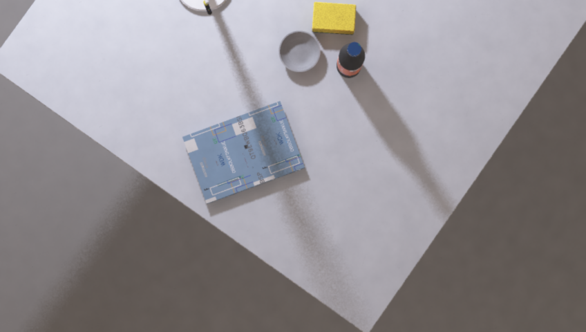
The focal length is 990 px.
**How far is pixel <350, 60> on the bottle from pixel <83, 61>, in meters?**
0.66 m.

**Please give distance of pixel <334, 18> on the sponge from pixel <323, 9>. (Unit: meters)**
0.03 m.

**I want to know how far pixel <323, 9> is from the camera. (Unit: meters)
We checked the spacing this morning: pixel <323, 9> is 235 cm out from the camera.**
2.35 m.

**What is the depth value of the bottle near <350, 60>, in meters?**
2.21 m.

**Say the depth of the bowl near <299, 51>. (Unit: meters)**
2.38 m.

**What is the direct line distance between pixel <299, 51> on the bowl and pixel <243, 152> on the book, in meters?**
0.28 m.

